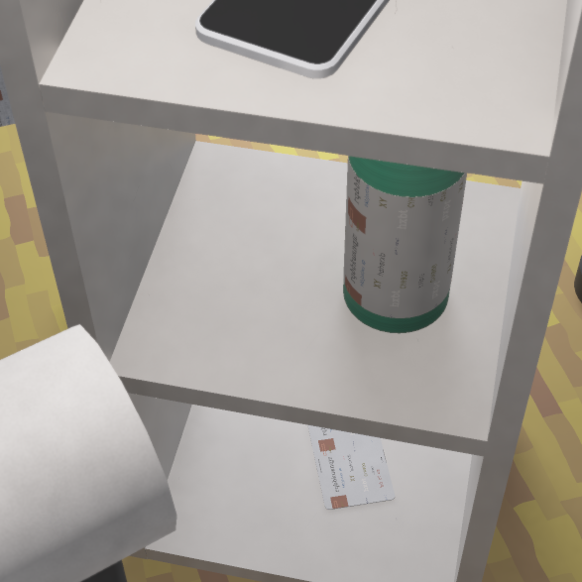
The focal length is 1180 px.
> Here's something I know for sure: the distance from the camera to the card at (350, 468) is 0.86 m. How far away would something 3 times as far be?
2.58 m.
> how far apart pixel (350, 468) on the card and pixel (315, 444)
Roughly 0.032 m.
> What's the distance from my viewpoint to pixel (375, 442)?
Roughly 0.874 m.
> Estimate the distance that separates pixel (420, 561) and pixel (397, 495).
Roughly 0.054 m.
